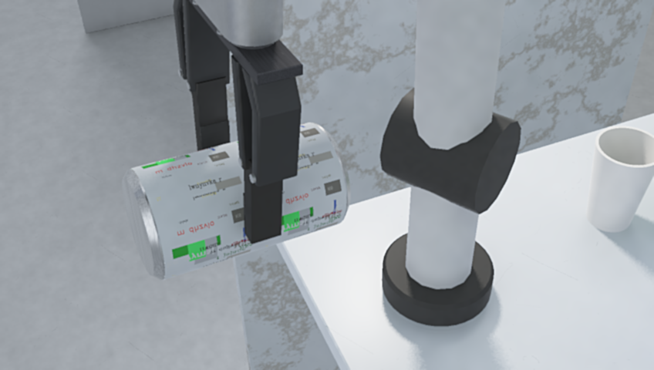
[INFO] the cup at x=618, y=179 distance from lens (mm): 865
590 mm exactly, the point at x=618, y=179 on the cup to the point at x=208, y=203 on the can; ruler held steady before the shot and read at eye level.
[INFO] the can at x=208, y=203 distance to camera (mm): 427
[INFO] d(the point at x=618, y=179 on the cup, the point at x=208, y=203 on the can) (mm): 590
